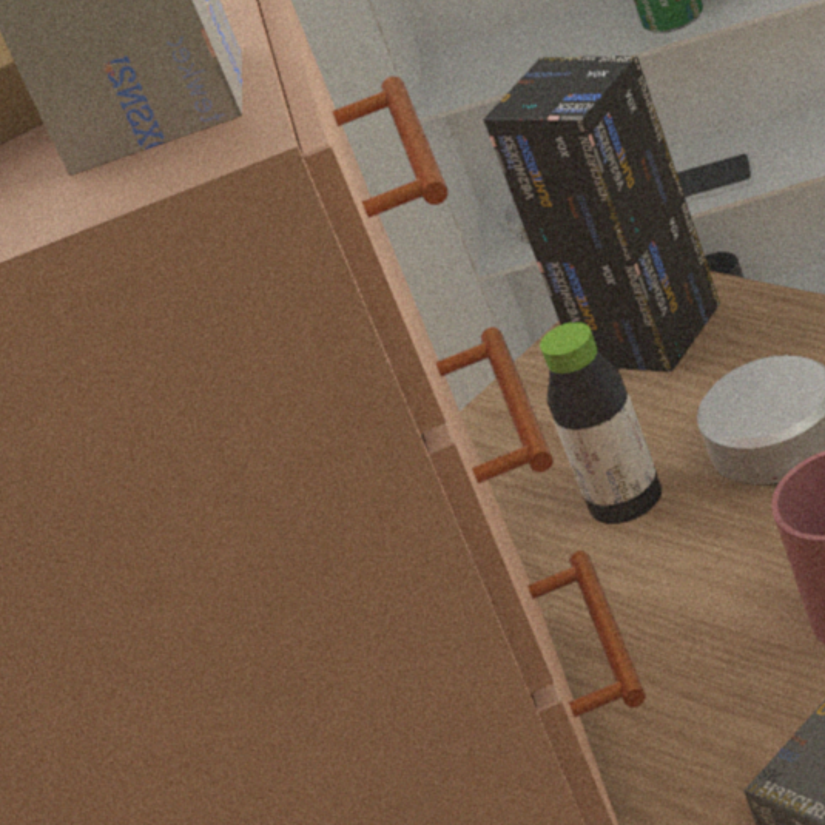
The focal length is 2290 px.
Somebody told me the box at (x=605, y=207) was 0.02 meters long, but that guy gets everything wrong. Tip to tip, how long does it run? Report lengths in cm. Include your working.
Distance ≈ 144.8 cm
Edges: (550, 57), (655, 370)
Apparent size = √((655 − 550)² + (370 − 57)²) = 330 px
Real size = distance × apparent size ÷ focal length = 144.8 × 330 ÷ 2290 = 20.9 cm
